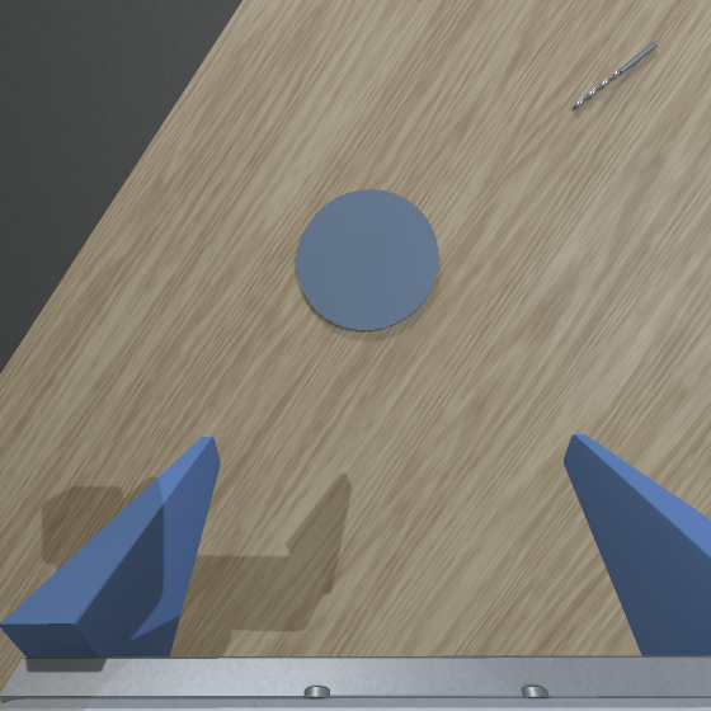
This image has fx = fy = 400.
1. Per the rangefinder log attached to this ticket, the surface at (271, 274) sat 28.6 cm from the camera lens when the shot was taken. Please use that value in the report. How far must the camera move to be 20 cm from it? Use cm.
8.6 cm
